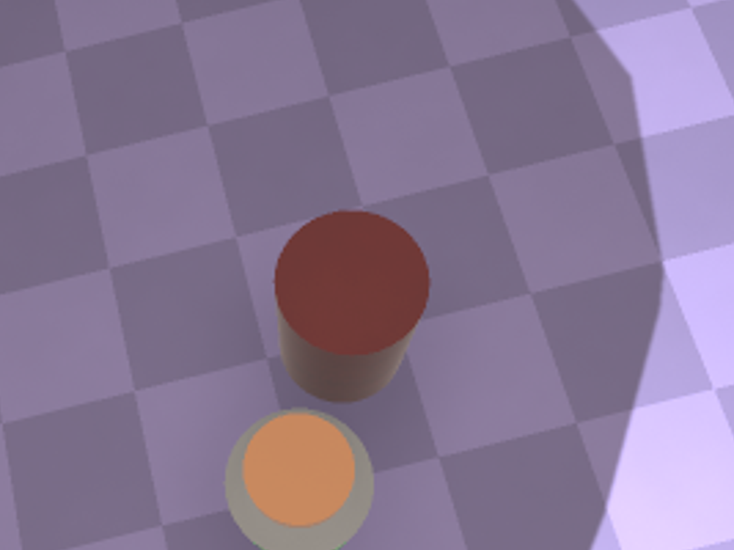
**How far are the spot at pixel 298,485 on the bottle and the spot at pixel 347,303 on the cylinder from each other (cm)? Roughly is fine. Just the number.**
7

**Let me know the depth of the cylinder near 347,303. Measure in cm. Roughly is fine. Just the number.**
26

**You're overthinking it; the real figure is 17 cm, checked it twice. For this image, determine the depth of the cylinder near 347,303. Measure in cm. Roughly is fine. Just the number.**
17

